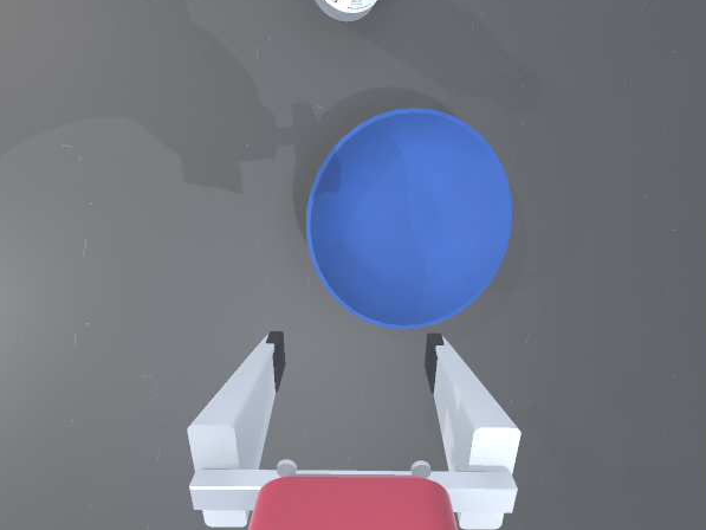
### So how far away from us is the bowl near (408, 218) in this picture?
Roughly 31.2 centimeters

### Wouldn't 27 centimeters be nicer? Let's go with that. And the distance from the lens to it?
Roughly 31.2 centimeters

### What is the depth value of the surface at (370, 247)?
Roughly 31 centimeters

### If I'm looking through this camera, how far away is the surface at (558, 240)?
Roughly 35.7 centimeters

